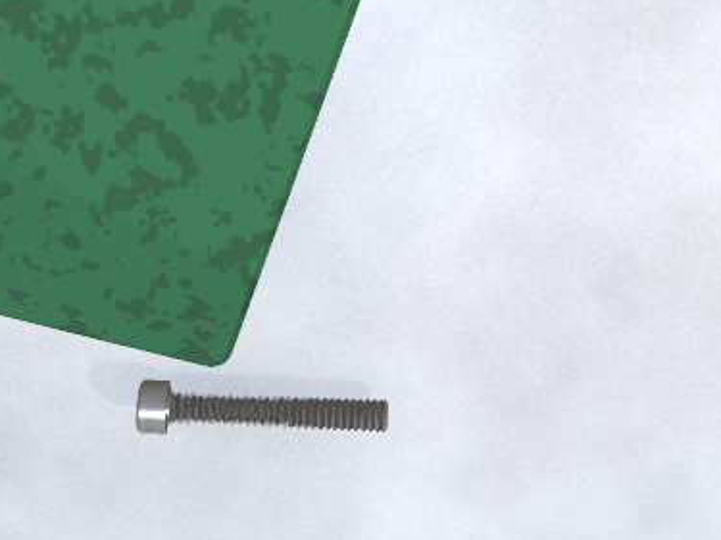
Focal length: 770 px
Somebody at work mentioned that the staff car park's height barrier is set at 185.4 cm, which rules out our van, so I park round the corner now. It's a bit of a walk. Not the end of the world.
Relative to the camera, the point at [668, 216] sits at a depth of 13.3 cm.
